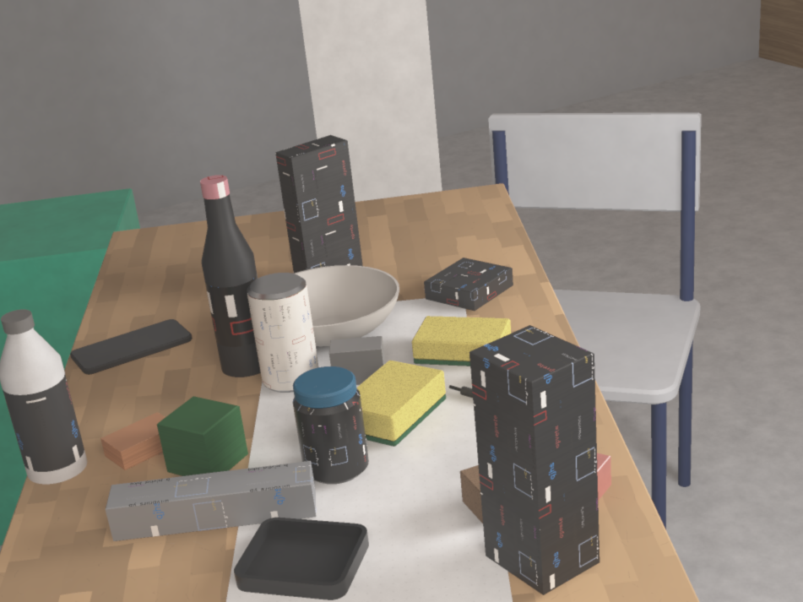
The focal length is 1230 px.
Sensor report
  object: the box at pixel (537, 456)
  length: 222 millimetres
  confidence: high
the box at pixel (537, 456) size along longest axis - 222 millimetres
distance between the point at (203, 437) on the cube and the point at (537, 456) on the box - 386 millimetres
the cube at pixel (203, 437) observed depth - 1205 millimetres
